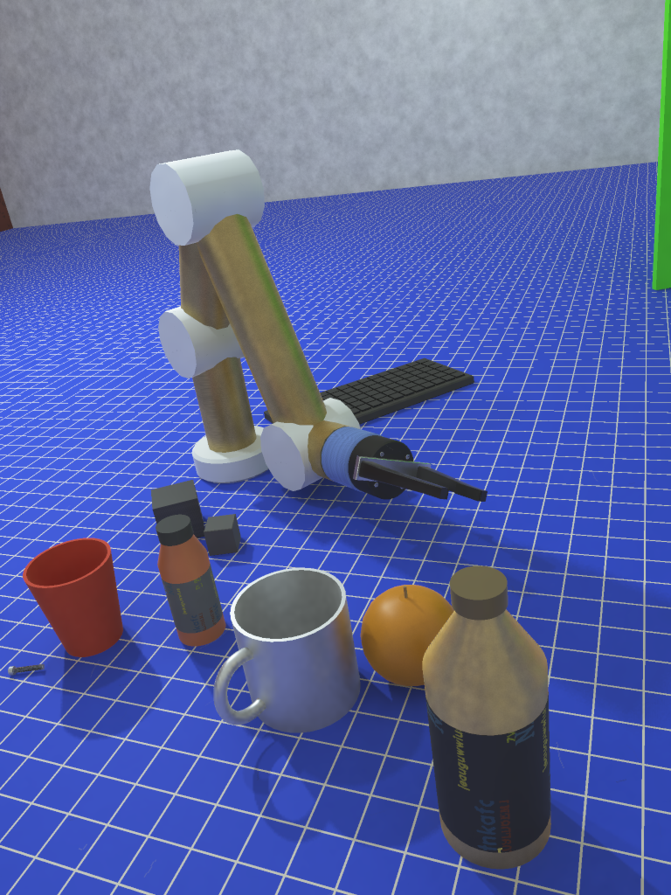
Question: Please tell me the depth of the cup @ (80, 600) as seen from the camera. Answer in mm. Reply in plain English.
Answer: Roughly 633 mm.

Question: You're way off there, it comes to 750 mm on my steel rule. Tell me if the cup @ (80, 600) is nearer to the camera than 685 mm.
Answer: No.

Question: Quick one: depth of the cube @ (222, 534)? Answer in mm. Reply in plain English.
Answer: That's 923 mm.

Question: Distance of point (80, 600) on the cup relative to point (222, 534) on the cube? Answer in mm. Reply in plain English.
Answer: 215 mm

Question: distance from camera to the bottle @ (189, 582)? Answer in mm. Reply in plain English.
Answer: The depth is 745 mm.

